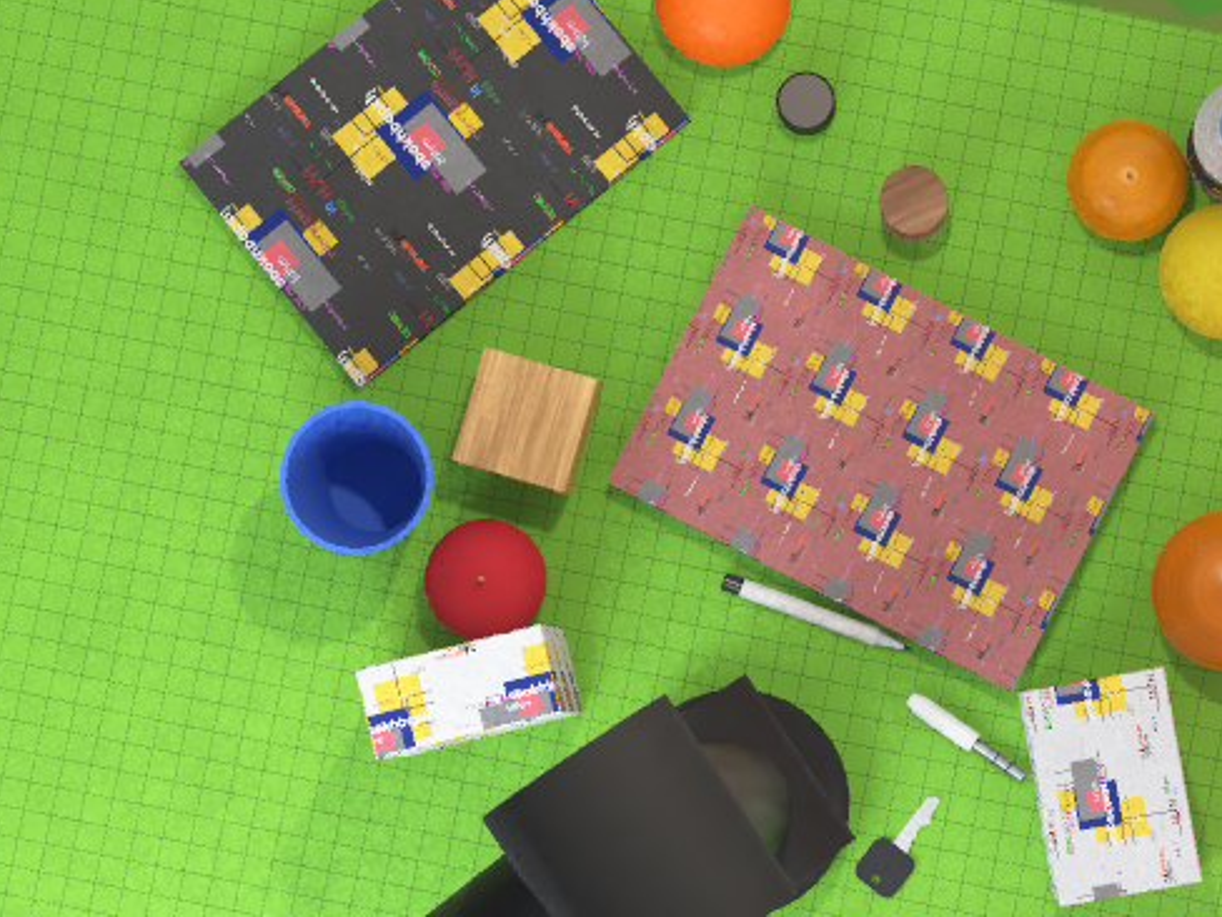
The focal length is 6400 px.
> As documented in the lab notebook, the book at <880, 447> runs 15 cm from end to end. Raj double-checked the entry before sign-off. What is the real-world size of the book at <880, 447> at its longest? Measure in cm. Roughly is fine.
15 cm
